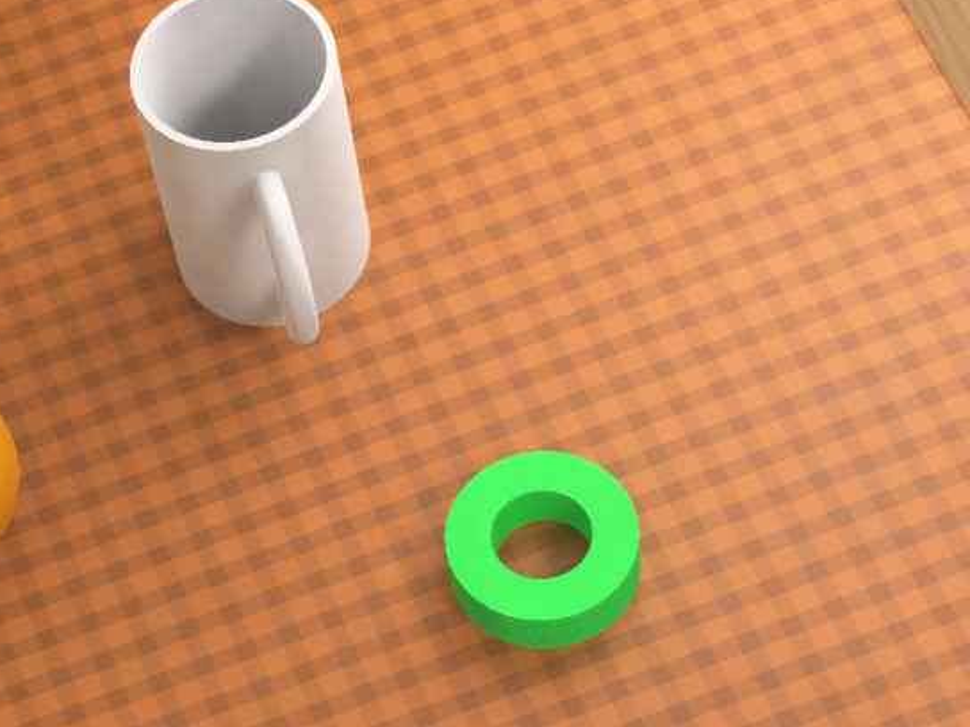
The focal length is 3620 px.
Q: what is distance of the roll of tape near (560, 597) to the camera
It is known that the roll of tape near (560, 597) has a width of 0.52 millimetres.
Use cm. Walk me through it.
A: 0.52 millimetres can't be right, so I'll go by the picture.
Real size ≈ 5.9 cm
Endpoints: (449, 560), (638, 539)
Size in the image = √((638 - 449)² + (560 - 539)²) = 190 px
Depth = focal length · real size / size in the image = 3620 · 5.9 / 190 = 112.4 cm
